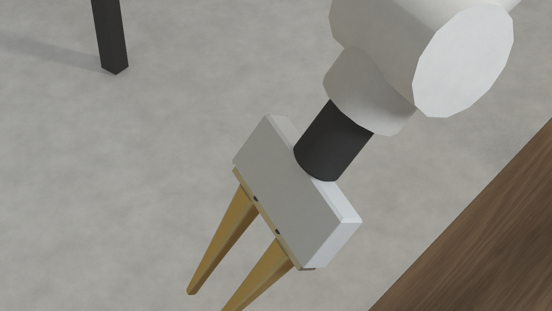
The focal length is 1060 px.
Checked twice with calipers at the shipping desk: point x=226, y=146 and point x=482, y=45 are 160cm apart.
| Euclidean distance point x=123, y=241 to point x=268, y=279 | 130cm |
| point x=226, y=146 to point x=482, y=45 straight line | 160cm |
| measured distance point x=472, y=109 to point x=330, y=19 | 166cm |
